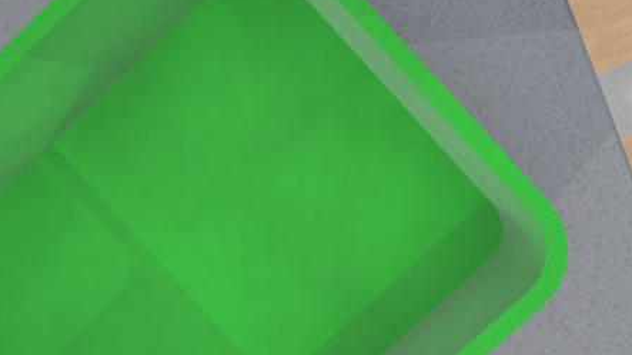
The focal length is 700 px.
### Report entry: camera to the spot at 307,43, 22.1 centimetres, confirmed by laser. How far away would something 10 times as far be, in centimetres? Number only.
221

